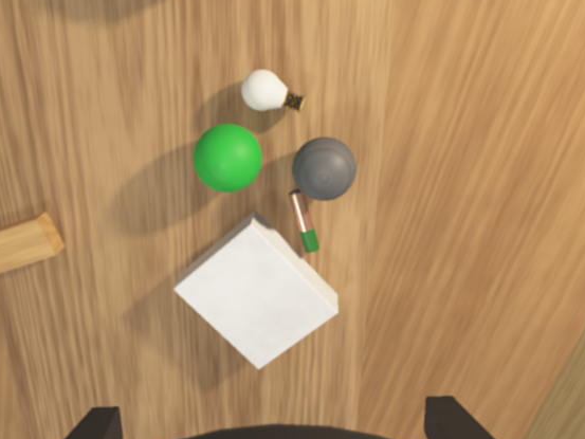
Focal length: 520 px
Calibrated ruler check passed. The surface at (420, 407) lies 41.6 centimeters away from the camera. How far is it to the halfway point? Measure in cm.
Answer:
That comes to 20.8 centimeters.
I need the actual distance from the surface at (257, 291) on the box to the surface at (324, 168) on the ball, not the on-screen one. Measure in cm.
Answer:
10.1 centimeters
